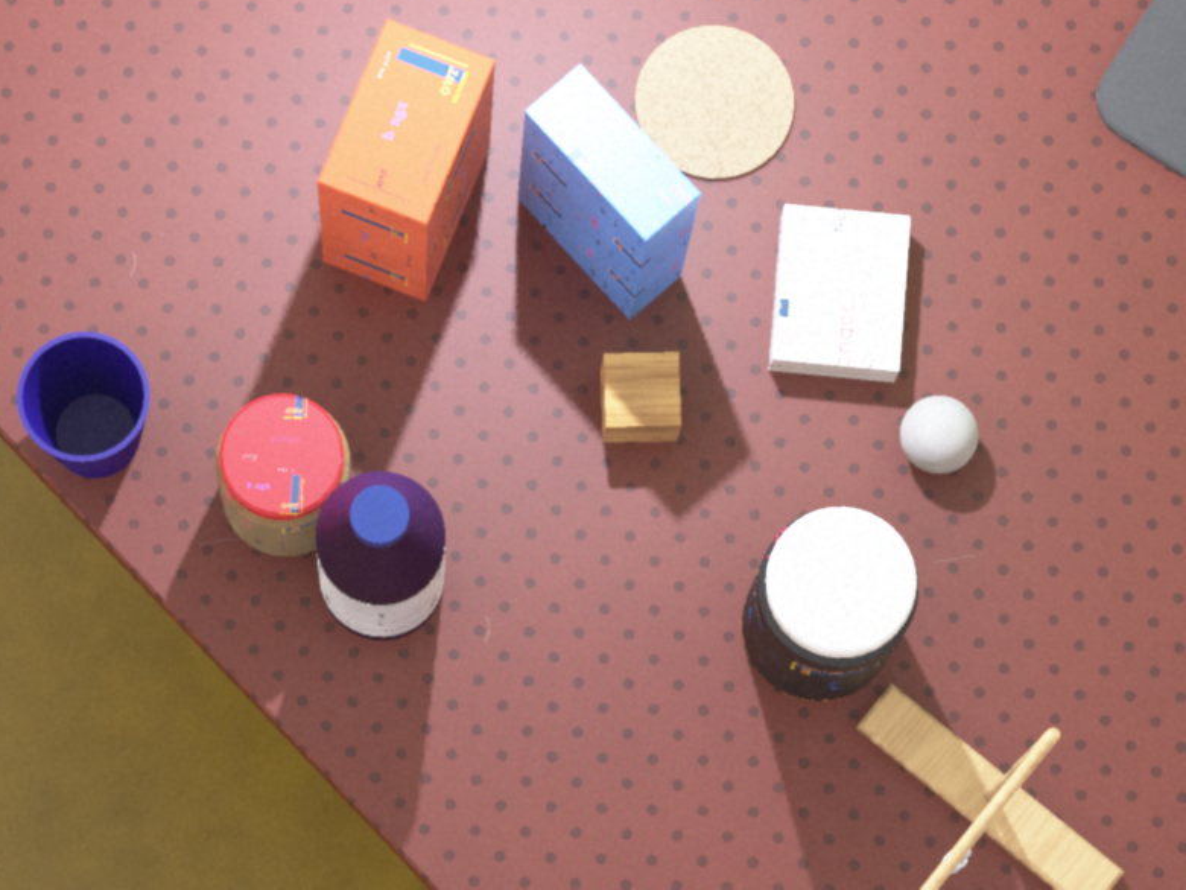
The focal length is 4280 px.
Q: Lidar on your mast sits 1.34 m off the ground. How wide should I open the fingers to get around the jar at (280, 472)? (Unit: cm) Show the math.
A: Depth ≈ 226.9 cm
Edges: (220, 443), (327, 496)
Size in the image = √((327 − 220)² + (496 − 443)²) = 119 px
Real size = depth × size in the image ÷ focal length = 226.9 × 119 ÷ 4280 = 6.3 cm
